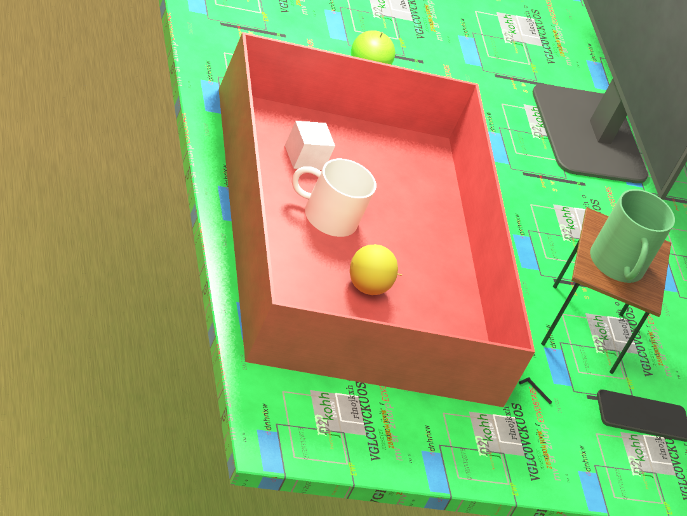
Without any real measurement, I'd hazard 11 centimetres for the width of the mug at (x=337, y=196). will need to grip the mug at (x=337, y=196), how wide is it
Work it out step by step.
Depth ≈ 376.5 cm
Edge pixels: (293, 174), (365, 209)
Apparent size = √((365 − 293)² + (209 − 174)²) = 80 px
Focal length ≈ 2480 px
True size = depth × apparent size ÷ focal length = 376.5 × 80 ÷ 2480 = 12.1 cm
